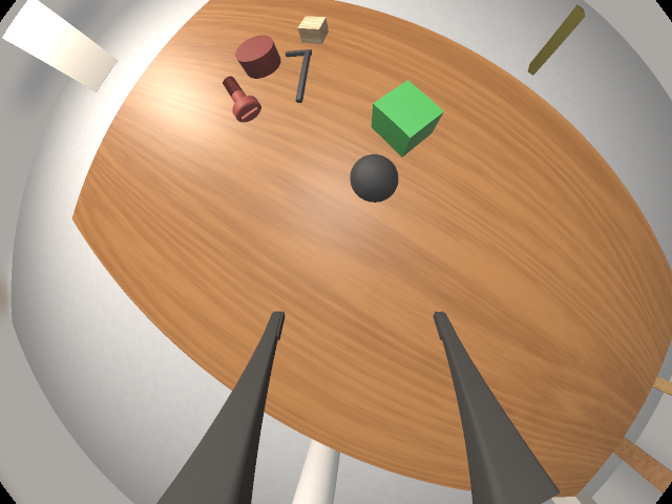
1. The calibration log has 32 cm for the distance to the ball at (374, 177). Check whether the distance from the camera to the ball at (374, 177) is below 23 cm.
No.
